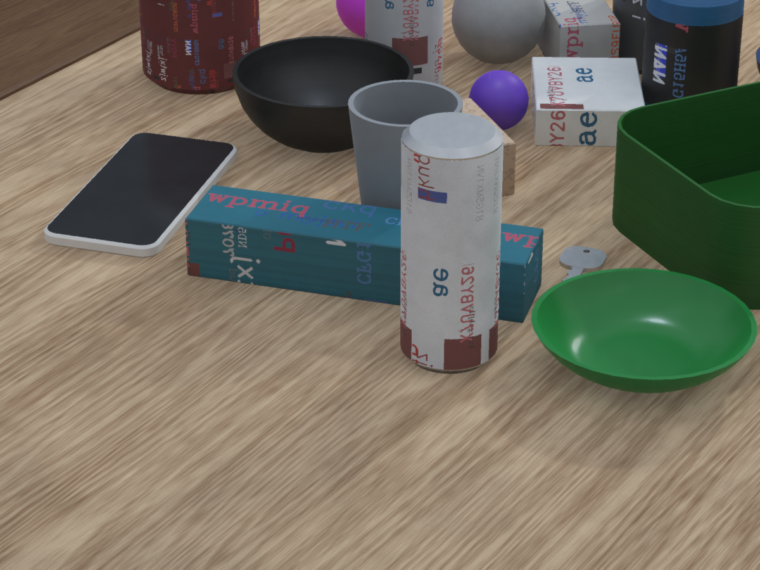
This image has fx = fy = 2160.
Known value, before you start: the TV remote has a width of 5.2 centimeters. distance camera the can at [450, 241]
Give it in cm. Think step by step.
True span: about 14.0 cm
Opposite edges: (451, 373), (452, 112)
Span in pixels = sqrt((452 - 451)^2 + (373 - 112)^2) = 261 px
Distance = focal length * true span / span in pixels = 2160 * 14.0 / 261 = 115.9 cm
